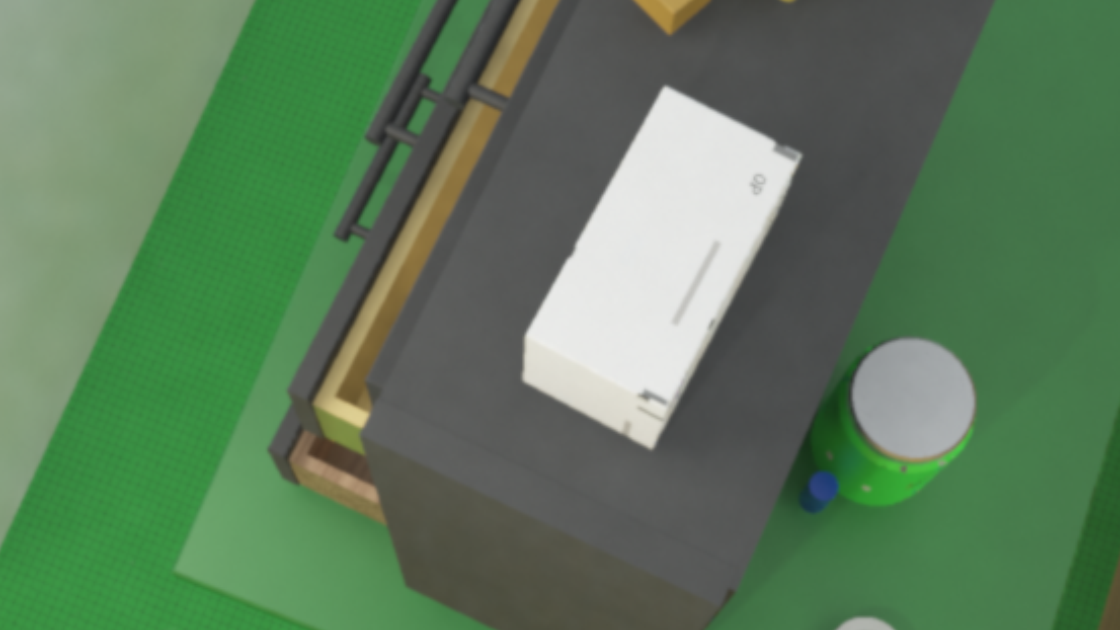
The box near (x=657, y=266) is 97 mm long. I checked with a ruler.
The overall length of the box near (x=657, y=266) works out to 97 mm.
